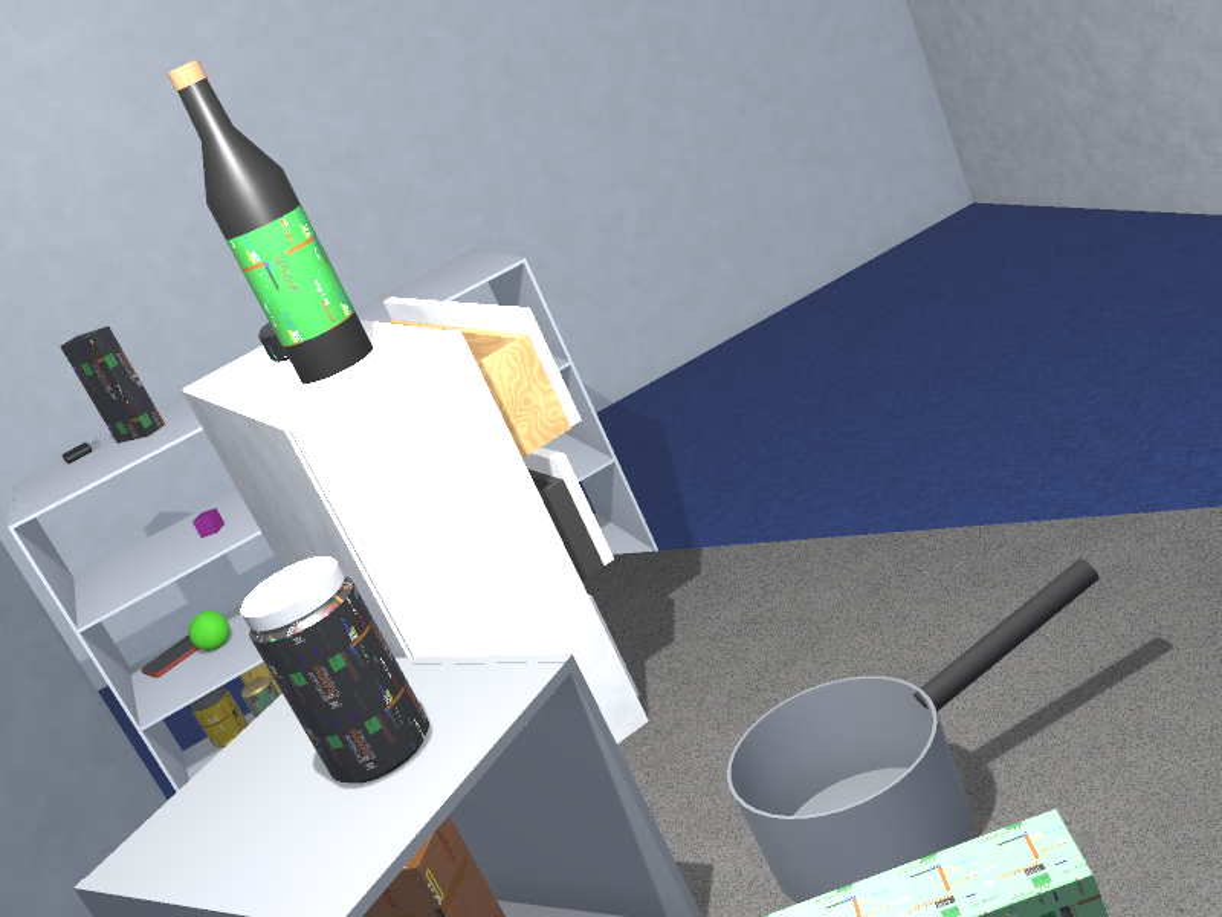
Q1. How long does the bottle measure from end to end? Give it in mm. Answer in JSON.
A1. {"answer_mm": 301}

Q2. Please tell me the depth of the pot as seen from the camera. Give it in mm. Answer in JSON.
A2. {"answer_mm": 1194}

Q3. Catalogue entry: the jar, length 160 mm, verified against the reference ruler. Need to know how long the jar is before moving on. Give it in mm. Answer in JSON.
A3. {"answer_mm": 160}

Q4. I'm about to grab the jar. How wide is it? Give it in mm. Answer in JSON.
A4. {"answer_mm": 77}

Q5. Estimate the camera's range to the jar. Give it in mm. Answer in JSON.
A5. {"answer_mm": 971}

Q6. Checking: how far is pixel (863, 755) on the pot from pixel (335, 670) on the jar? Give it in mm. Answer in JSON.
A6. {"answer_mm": 493}

